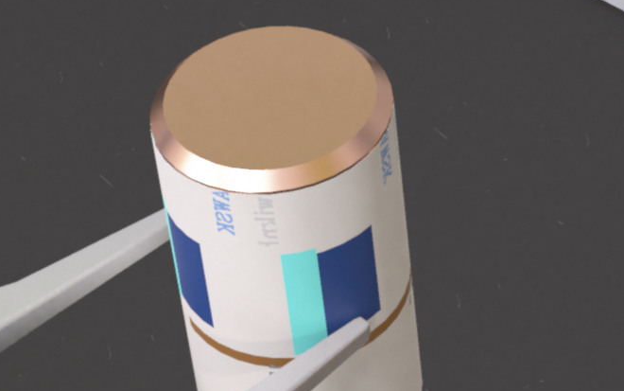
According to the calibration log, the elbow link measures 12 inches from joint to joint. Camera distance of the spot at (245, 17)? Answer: Roughly 78.7 inches.
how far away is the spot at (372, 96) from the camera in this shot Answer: That's 30.8 inches.
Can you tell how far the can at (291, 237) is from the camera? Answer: Depth: 30.5 inches.
